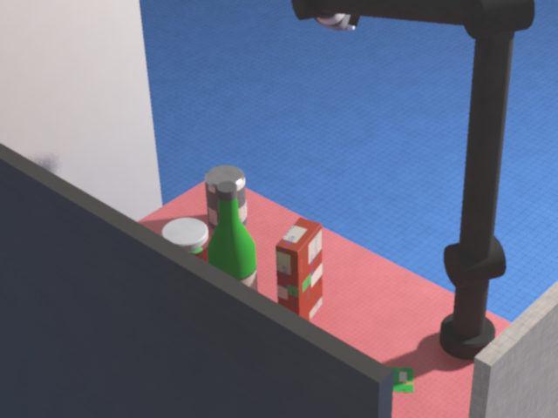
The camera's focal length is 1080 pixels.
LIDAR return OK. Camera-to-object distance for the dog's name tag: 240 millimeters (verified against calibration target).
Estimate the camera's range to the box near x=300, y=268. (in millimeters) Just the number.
1721
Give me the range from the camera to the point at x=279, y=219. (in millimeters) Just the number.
2055
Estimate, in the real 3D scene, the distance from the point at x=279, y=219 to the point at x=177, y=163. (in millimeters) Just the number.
1603
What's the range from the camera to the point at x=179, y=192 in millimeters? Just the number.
3470
